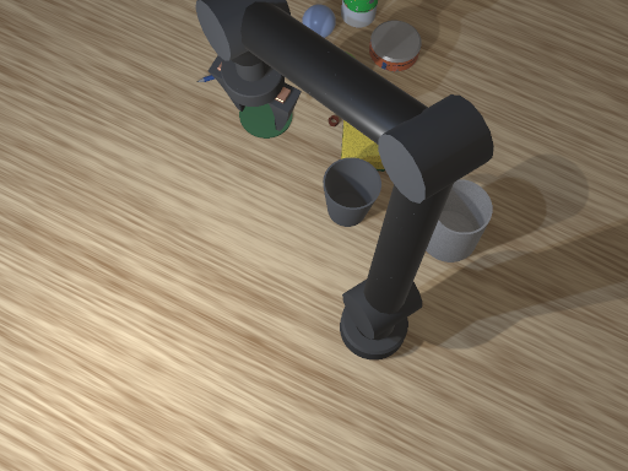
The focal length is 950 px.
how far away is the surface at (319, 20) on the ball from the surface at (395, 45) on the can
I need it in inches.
5.3
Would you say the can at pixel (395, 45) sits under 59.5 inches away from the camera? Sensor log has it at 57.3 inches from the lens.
Yes
